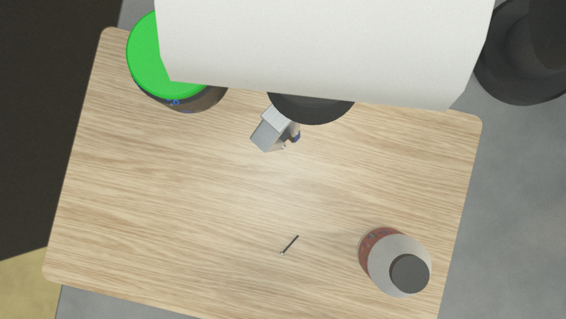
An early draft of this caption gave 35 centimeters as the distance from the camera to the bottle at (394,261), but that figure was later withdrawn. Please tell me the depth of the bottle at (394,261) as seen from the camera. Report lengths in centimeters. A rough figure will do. About 47 centimeters from the camera.
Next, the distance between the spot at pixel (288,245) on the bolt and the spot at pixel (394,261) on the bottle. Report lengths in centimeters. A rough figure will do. I'd say 15 centimeters.
